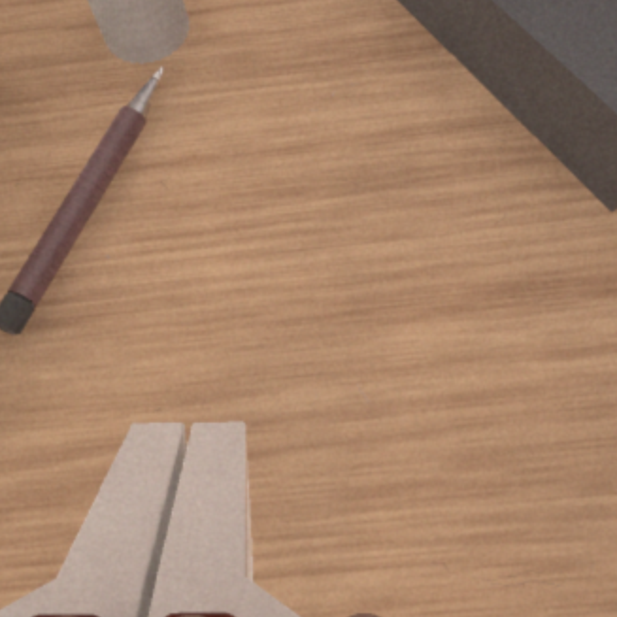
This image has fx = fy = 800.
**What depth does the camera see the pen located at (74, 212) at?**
208 millimeters

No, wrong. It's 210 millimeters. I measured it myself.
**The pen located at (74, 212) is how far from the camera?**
210 millimeters

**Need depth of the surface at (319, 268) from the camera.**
205 millimeters

